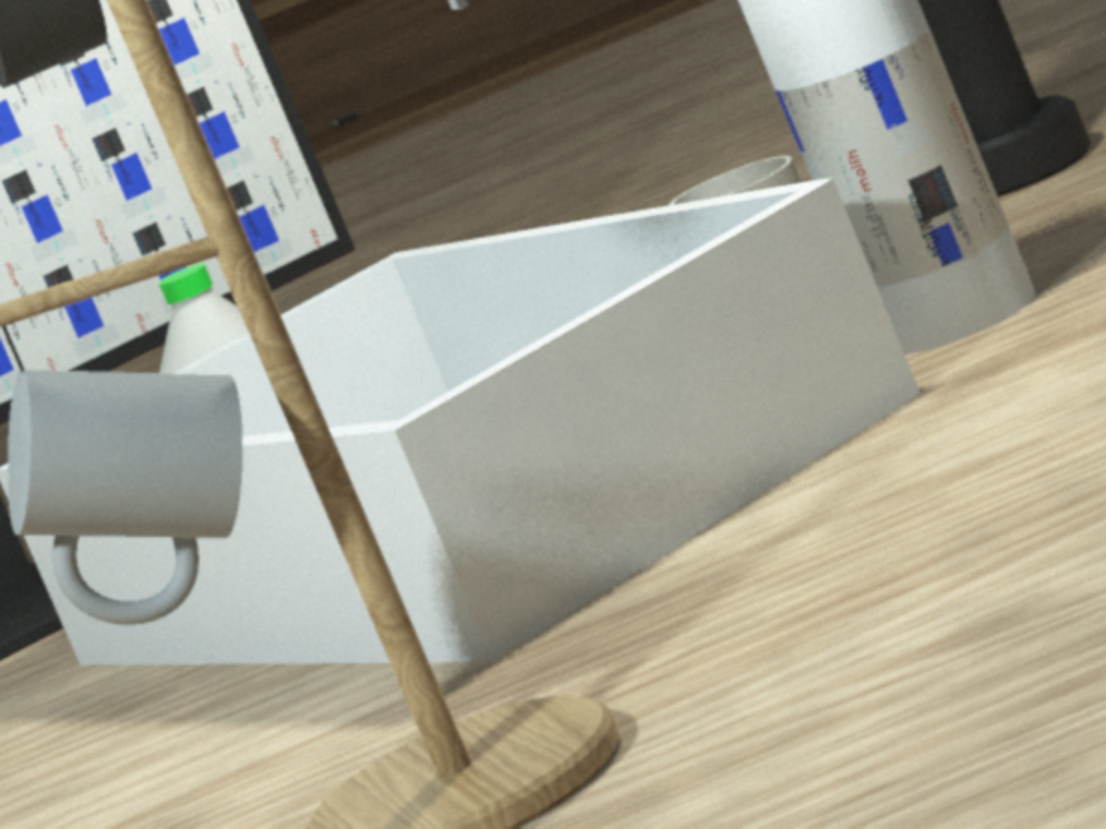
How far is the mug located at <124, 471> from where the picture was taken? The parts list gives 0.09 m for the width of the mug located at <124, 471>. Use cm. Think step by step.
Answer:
Physical size = 9.0 cm (your figure)
Edges: (10, 495), (239, 500)
Apparent size = √((239 - 10)² + (500 - 495)²) = 229 px
Focal length ≈ 3840 px
Depth = focal length · physical size / apparent size = 3840 · 9.0 / 229 = 150.9 cm
